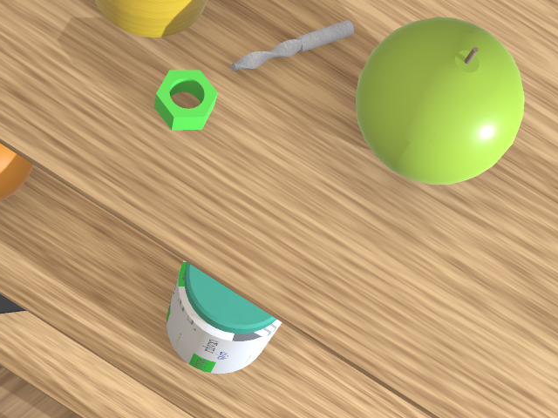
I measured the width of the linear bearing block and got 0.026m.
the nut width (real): 0.027m
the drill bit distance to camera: 0.491m
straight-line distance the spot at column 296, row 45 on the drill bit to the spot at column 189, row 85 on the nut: 0.062m
